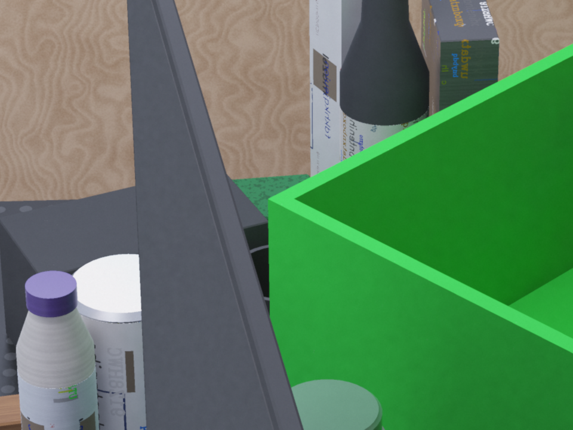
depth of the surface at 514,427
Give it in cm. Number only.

150.1

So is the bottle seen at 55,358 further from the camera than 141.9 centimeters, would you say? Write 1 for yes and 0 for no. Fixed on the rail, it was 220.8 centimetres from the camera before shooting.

1

